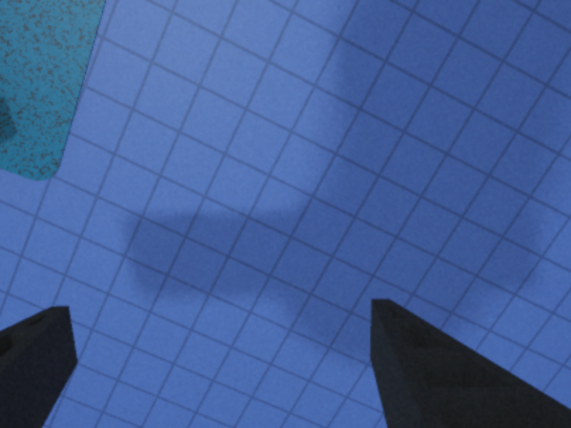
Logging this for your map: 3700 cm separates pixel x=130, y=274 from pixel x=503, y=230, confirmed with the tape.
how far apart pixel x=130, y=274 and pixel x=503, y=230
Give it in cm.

That 3700 cm doesn't fit this picture. I'd estimate 18.9 cm.

